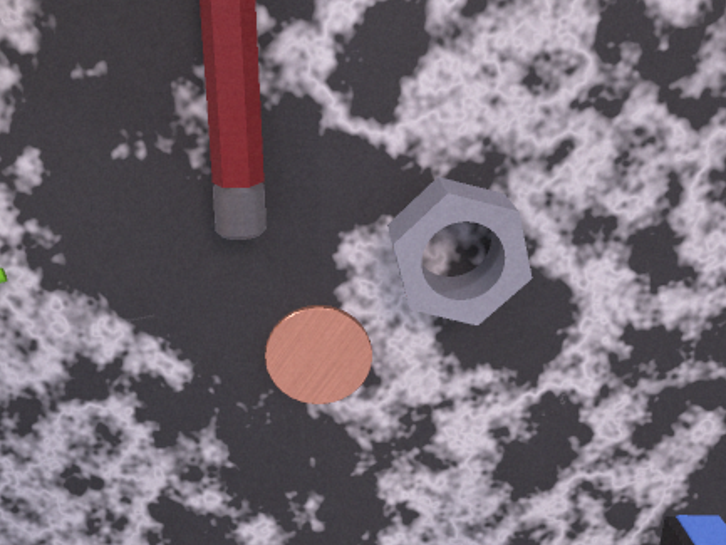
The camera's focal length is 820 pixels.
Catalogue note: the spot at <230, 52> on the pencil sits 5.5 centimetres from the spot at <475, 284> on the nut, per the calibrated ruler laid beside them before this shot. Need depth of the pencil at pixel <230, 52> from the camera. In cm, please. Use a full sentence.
The distance from the camera to the pencil at pixel <230, 52> is 12.1 centimetres.
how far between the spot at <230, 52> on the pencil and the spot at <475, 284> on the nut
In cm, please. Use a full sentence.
Going straight from the spot at <230, 52> on the pencil to the spot at <475, 284> on the nut covers 5.5 centimetres.
